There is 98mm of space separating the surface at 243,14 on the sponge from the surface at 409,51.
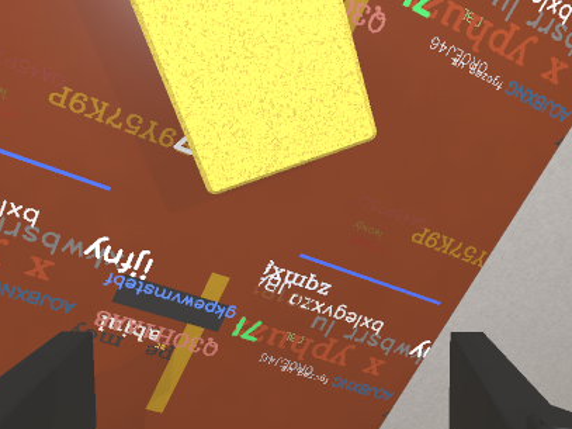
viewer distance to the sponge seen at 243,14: 229mm
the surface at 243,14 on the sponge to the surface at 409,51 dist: 98mm
